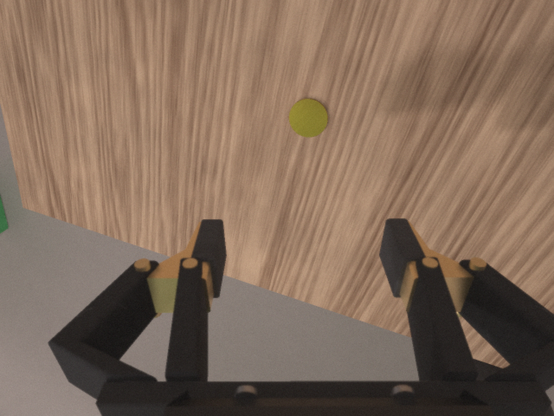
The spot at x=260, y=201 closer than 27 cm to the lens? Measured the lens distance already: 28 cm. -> no
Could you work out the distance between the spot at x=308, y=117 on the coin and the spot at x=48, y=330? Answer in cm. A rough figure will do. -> I get 229 cm.
